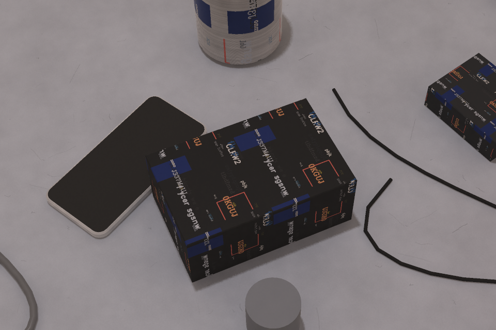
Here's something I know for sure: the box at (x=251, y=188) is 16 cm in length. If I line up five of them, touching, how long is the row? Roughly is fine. 80 cm
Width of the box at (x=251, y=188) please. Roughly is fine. About 11 cm
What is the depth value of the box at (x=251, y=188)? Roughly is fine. About 72 cm
